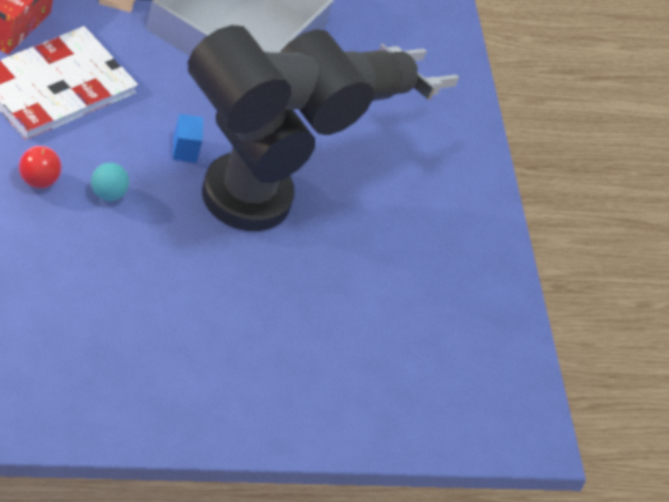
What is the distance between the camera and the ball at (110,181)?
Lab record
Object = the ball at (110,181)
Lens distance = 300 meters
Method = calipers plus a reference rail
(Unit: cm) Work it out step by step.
300 meters can't be right, so I'll go by the picture.
Actual size ~ 5.4 cm
Edge pixels: (91, 181), (127, 181)
Size in pixels = 127 - 91 = 36 px
Focal length ~ 2490 px
Distance from the camera = focal length * actual size / size in pixels = 2490 * 5.4 / 36 = 373.5 cm
